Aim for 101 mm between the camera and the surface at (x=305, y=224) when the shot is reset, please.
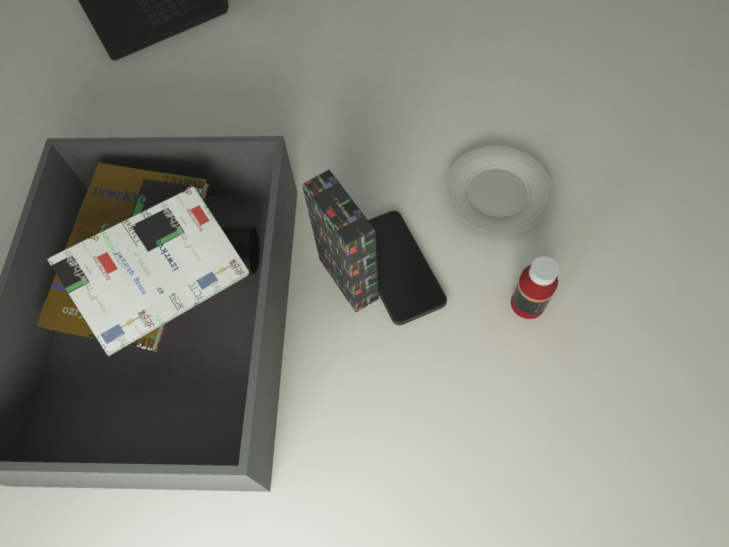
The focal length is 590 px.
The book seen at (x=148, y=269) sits 657 mm from the camera.
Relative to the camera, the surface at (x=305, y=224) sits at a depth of 811 mm.
